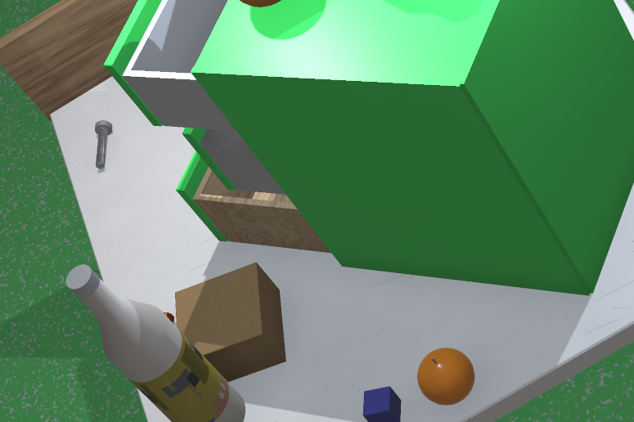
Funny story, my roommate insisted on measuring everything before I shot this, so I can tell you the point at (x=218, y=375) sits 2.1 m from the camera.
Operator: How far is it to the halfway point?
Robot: 1.05 m
